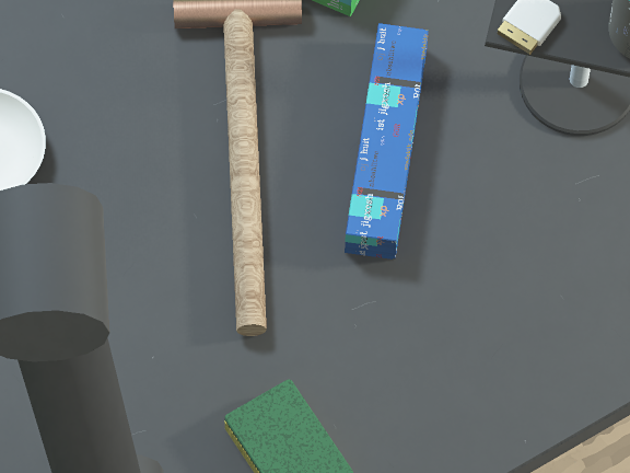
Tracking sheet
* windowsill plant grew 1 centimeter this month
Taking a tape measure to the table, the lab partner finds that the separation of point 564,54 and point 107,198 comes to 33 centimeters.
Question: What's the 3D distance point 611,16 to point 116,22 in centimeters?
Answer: about 38 centimeters

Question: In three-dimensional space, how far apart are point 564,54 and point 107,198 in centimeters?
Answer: 33 centimeters

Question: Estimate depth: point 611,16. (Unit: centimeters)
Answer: about 229 centimeters

